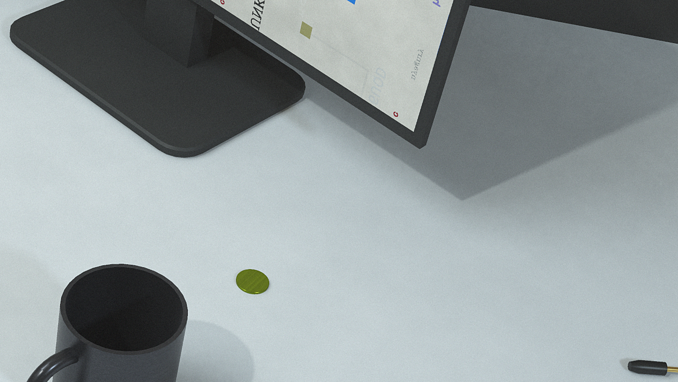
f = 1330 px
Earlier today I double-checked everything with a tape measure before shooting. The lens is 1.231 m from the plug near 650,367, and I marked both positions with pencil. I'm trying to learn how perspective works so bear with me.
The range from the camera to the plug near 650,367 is 1.231 m.
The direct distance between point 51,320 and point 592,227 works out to 0.576 m.
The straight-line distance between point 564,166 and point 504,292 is 0.236 m.
